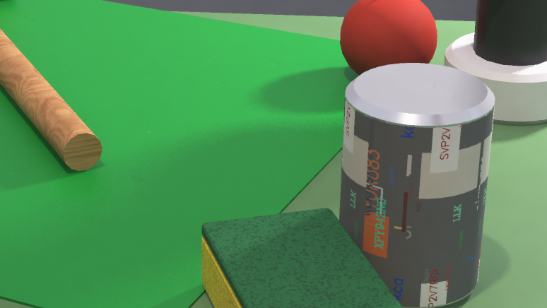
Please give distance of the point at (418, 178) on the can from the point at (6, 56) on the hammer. That's roughly 37.9 cm.
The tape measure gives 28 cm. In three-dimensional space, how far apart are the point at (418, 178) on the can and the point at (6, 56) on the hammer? You said it's 28 cm.
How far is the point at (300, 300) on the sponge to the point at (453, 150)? It comes to 7.8 cm.
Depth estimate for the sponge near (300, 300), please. 51.9 cm from the camera.
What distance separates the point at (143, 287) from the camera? 57.7 cm.
